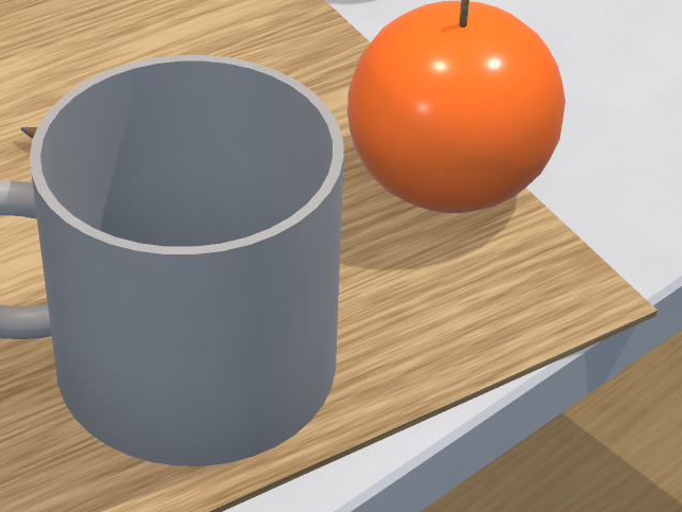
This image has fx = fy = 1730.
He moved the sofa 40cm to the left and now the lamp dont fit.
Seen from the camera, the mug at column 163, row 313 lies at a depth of 45.9cm.
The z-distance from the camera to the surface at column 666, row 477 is 150.8cm.
